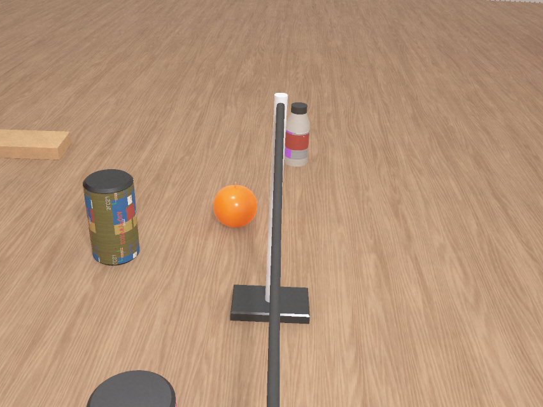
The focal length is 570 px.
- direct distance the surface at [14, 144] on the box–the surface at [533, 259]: 36.3 inches
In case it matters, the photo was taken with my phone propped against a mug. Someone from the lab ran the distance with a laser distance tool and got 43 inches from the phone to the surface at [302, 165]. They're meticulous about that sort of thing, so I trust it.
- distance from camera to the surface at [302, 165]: 43 inches
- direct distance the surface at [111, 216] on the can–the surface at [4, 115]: 26.4 inches
